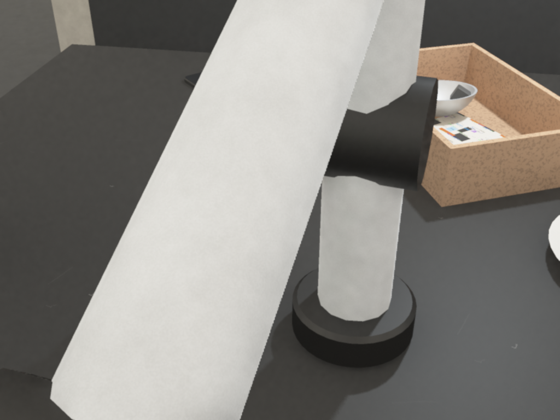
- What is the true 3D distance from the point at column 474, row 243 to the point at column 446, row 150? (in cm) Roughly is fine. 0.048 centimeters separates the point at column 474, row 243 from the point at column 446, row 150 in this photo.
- About 11 centimeters, going by the photo. Is 0.048 centimeters a typo?
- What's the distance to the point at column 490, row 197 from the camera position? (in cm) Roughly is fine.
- About 78 centimeters
